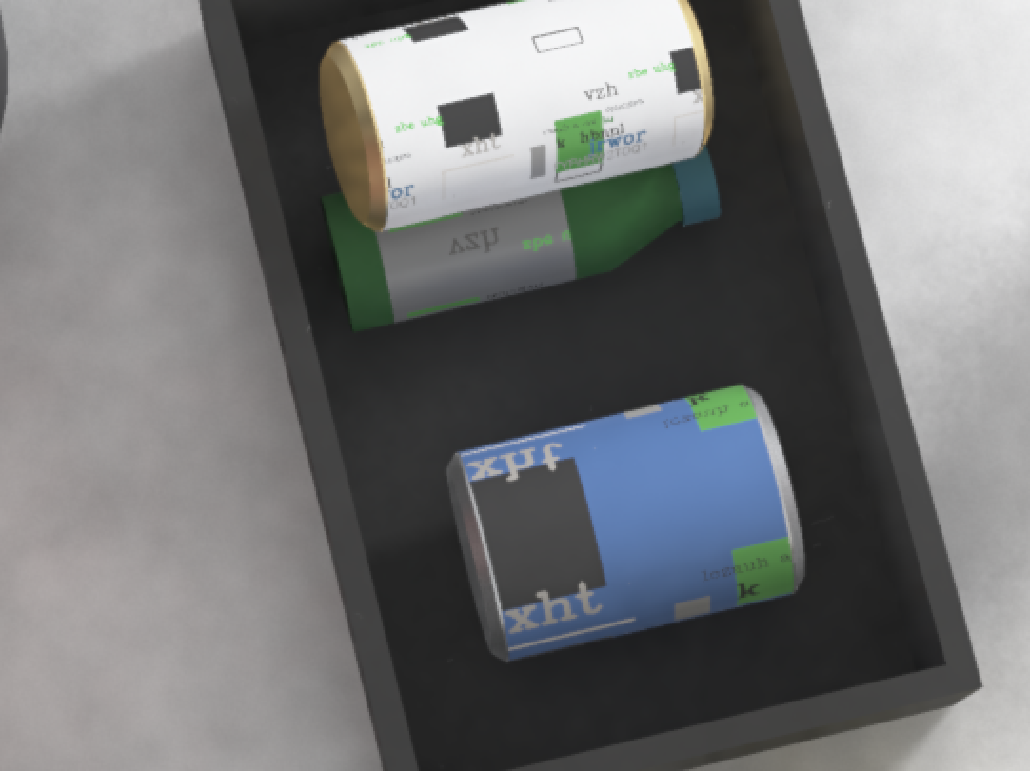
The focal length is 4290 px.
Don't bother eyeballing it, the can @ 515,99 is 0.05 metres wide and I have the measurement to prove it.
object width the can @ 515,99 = 0.05 metres
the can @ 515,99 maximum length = 0.1 metres
